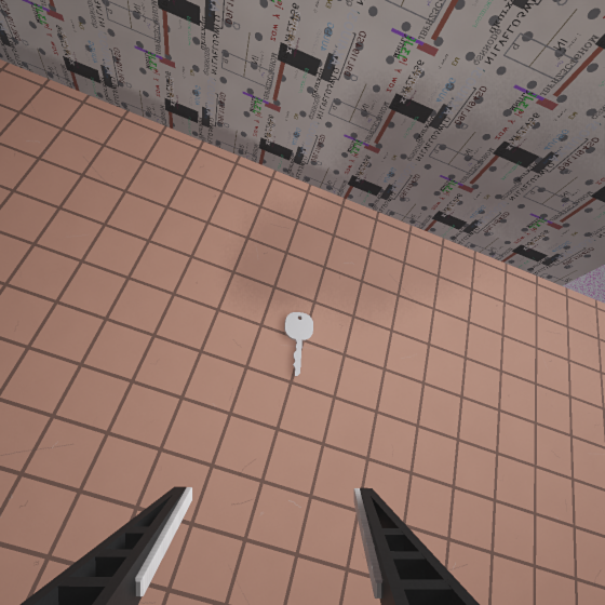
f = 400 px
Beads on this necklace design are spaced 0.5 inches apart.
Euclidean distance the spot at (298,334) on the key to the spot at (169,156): 8.9 inches
